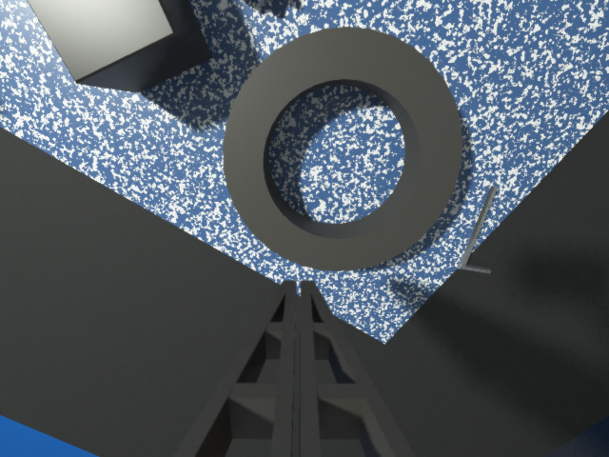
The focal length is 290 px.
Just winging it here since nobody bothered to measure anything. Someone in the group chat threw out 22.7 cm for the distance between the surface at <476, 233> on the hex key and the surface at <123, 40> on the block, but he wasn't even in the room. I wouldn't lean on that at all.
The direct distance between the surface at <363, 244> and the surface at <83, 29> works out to 14.6 cm.
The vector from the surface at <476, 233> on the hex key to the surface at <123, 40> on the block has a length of 19.6 cm.
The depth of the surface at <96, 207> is 17.6 cm.
